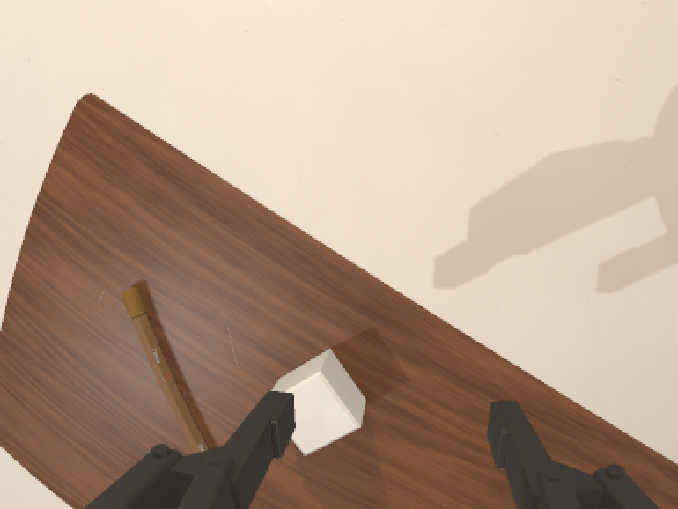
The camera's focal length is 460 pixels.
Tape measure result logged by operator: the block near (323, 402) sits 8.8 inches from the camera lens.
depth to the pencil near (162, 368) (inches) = 10.4
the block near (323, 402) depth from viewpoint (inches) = 8.8
